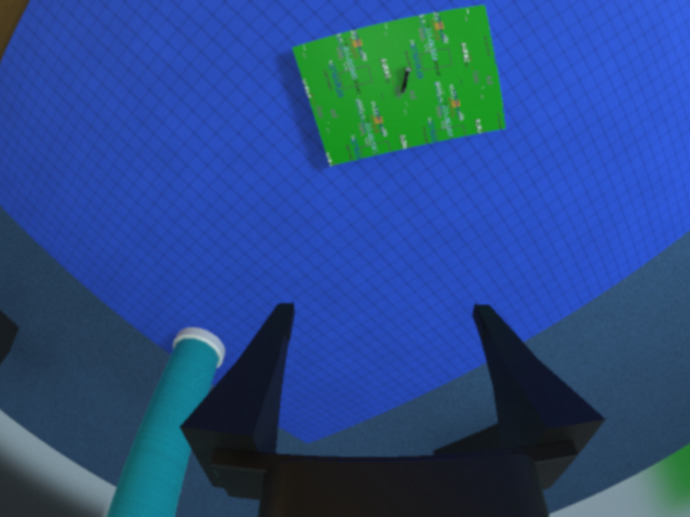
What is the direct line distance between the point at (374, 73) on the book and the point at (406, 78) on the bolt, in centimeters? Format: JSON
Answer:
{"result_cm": 3.3}
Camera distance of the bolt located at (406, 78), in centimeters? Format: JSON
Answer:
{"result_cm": 37.7}
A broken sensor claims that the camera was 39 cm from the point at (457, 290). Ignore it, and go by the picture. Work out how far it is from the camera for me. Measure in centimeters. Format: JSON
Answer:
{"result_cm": 55.3}
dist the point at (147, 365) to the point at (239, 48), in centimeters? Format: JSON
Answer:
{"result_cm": 208.1}
